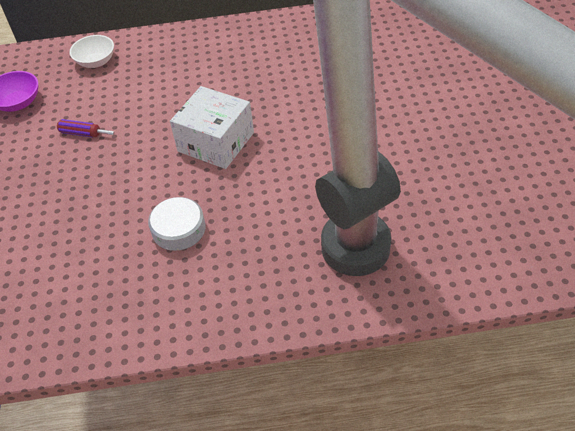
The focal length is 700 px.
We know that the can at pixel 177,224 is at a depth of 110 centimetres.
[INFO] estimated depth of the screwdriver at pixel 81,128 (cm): 127.4
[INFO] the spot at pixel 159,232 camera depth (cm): 109.1
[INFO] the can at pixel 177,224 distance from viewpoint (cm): 110
